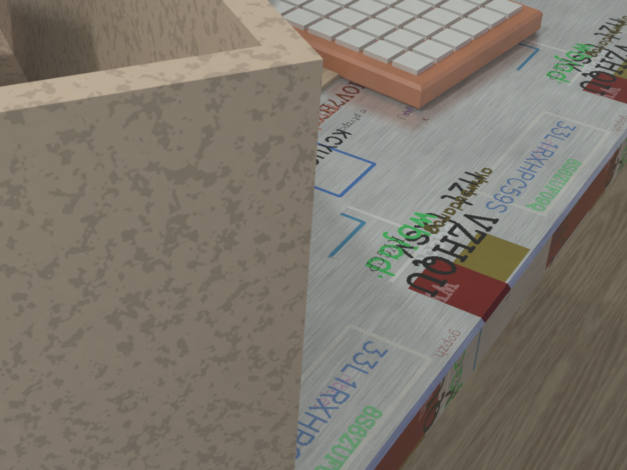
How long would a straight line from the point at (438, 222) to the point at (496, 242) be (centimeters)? 2.8
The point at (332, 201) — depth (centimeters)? 55.9
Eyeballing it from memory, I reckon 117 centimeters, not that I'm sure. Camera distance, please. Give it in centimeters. 55.9
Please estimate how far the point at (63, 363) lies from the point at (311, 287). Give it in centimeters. 19.6
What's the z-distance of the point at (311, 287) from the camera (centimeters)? 50.5
